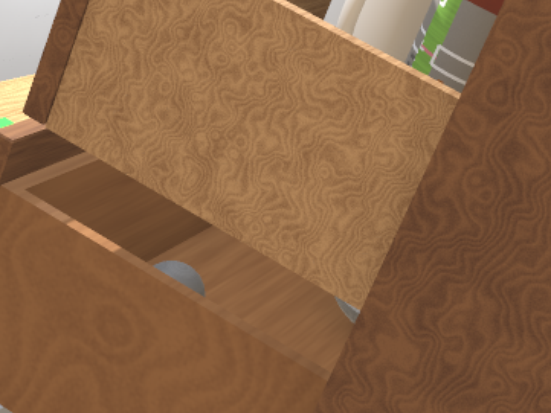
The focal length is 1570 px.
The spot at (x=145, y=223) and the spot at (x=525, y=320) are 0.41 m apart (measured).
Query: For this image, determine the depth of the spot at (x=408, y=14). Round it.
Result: 1.07 m.
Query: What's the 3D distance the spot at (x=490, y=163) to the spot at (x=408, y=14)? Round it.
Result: 0.35 m.
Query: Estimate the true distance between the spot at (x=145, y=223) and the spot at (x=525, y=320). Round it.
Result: 0.41 m.
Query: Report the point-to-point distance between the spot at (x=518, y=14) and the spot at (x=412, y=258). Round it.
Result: 0.13 m.
